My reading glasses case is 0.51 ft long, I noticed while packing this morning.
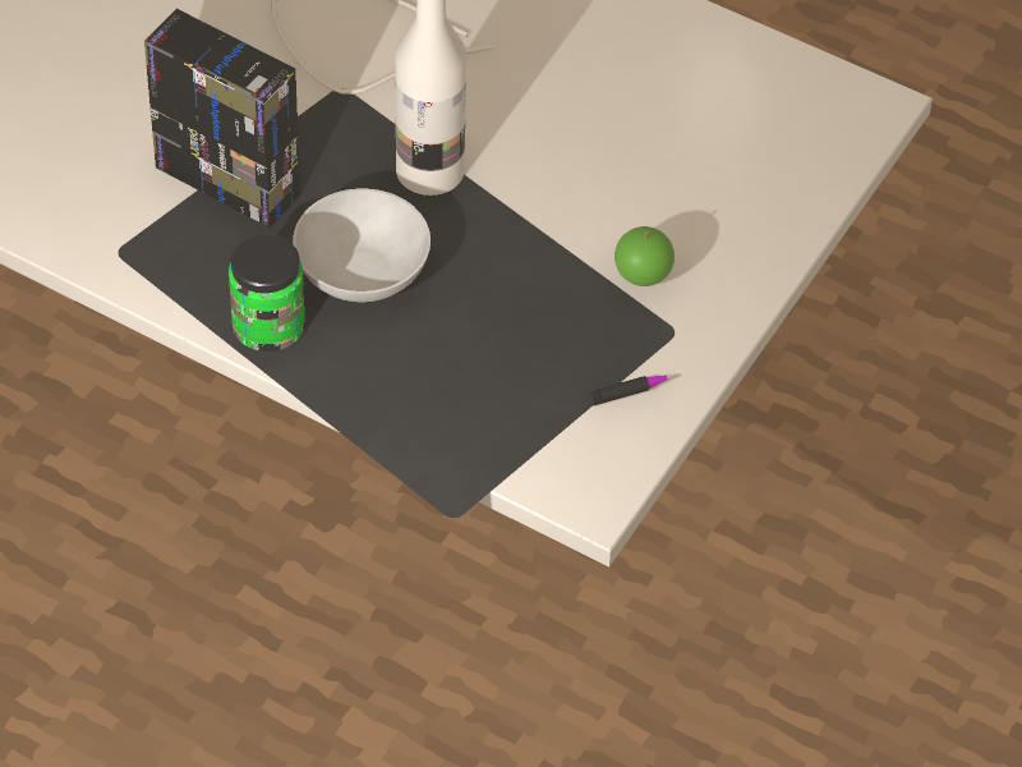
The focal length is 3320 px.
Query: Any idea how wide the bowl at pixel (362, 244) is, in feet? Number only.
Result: 0.5
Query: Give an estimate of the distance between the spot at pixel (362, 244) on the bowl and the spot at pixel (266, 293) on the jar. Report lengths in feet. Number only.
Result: 0.6
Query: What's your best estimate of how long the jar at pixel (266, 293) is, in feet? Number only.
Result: 0.4
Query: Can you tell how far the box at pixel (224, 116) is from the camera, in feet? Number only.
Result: 11.6
